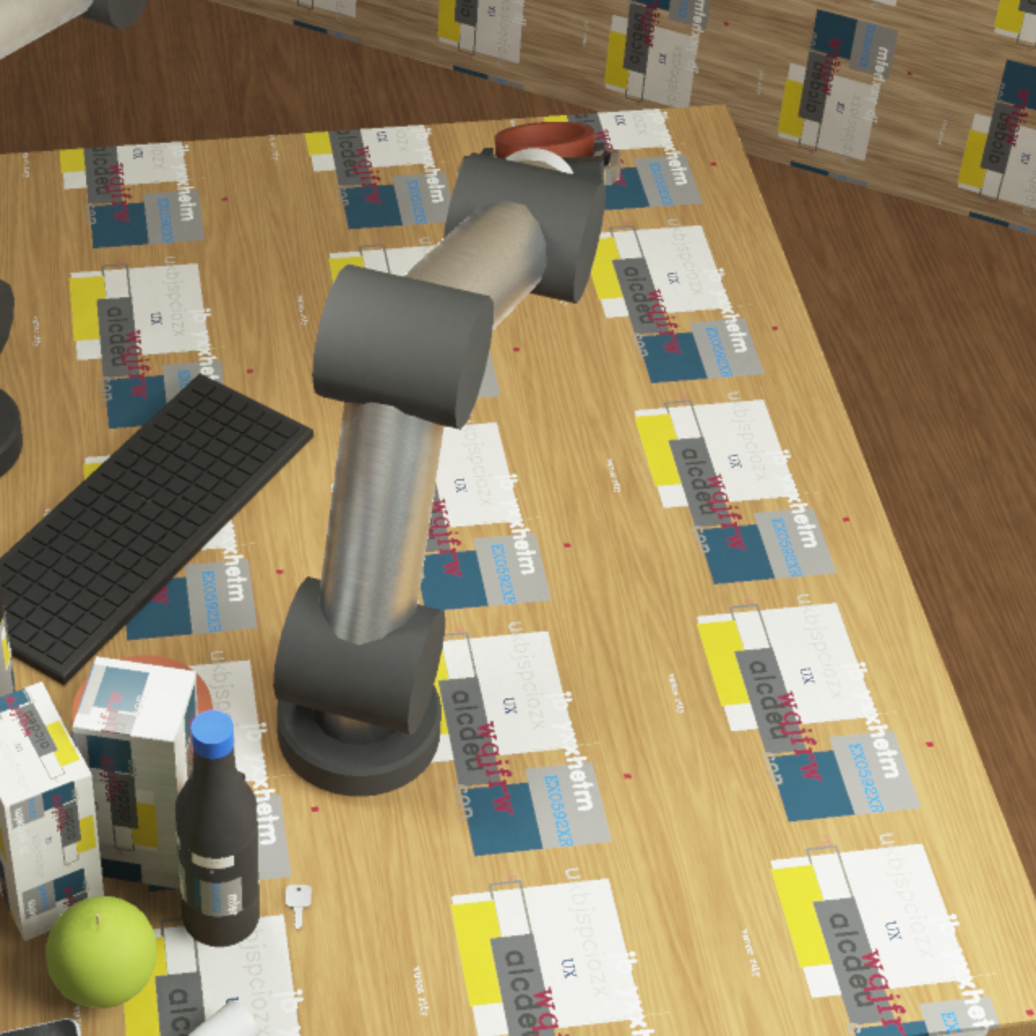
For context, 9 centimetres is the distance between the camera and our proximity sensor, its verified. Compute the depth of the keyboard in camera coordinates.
It's roughly 216 centimetres from the lens.
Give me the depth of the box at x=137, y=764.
Roughly 180 centimetres from the viewpoint.
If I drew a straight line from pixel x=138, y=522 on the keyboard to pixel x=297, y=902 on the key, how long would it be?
41 centimetres
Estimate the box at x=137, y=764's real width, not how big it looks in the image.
I'd estimate 7 centimetres.
